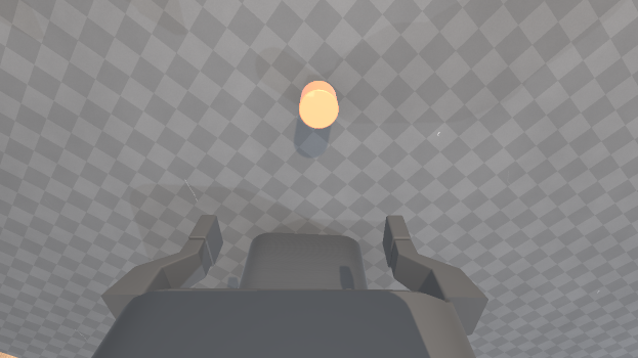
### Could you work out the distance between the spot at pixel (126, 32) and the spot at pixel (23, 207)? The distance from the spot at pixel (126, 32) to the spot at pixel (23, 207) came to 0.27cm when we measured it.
0.27cm can't be right. It looks like about 19.1cm.

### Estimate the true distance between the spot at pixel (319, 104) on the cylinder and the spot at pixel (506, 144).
About 15cm, straight-line.

